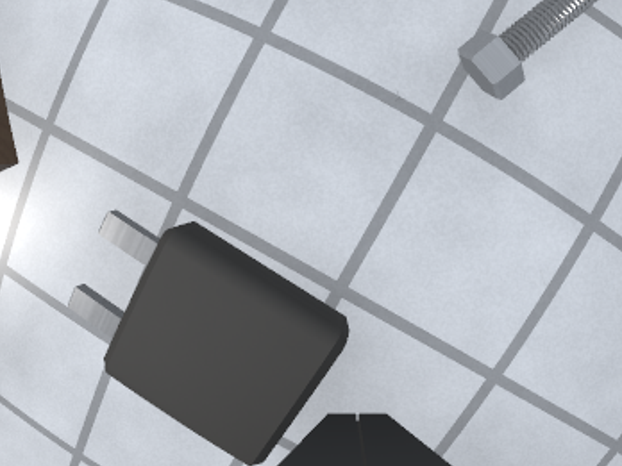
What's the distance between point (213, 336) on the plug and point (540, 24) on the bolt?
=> 98 millimetres
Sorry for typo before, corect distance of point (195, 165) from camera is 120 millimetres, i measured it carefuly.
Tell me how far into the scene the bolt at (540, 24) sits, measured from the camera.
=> 96 millimetres
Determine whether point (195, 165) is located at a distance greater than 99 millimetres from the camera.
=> Yes
